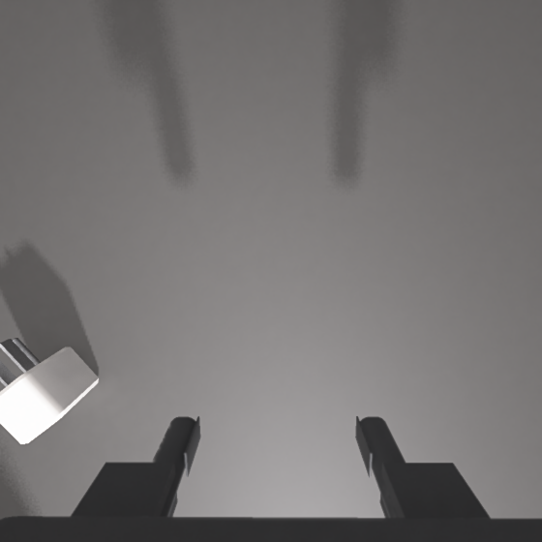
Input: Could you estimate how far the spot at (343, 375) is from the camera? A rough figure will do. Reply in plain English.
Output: About 0.19 meters from the camera.
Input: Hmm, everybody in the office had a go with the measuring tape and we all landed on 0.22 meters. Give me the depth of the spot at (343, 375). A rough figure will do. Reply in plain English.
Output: Depth: 0.22 meters.
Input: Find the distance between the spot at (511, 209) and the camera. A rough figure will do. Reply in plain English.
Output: It's 0.2 meters away.
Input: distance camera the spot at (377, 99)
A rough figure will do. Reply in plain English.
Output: The camera is 0.19 meters from the spot at (377, 99).
